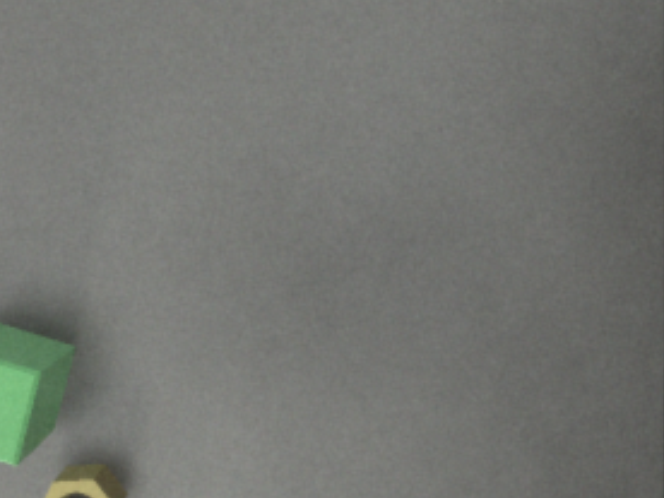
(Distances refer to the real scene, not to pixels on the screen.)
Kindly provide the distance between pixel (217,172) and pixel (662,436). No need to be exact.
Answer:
19 cm.
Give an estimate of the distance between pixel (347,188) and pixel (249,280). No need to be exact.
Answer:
5 cm.
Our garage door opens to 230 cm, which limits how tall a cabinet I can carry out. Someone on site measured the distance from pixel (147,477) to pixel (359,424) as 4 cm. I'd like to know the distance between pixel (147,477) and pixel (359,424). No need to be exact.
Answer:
4 cm.
